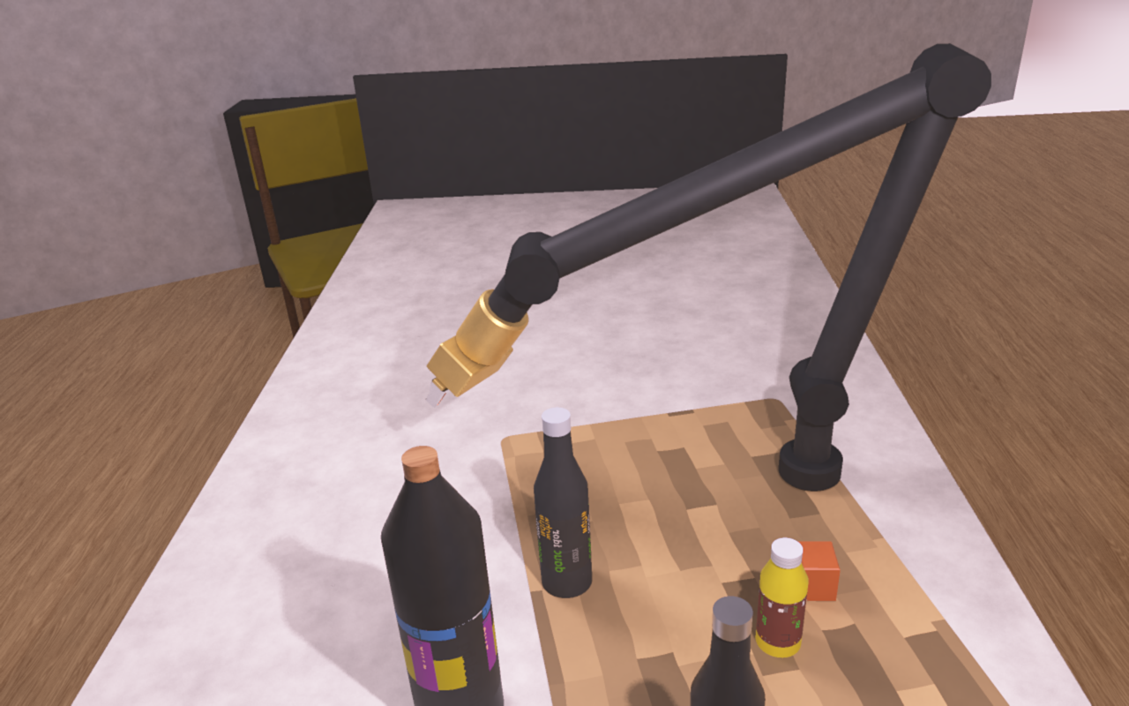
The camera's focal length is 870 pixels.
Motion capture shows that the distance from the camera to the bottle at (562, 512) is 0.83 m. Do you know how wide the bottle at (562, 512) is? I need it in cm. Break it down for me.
Depth: about 83.0 cm (given)
Edge pixels: (534, 504), (589, 501)
Size in pixels = sqrt((589 - 534)^2 + (504 - 501)^2) = 55 px
True size = depth * size in pixels / focal length = 83.0 * 55 / 870 = 5.2 cm
